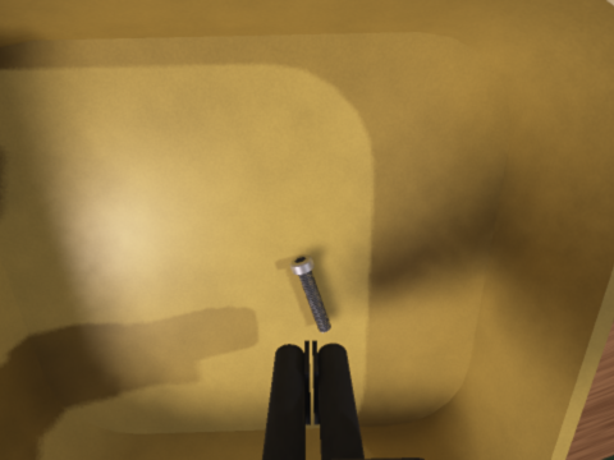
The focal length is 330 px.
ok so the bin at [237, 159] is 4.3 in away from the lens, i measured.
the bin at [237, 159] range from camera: 4.3 in
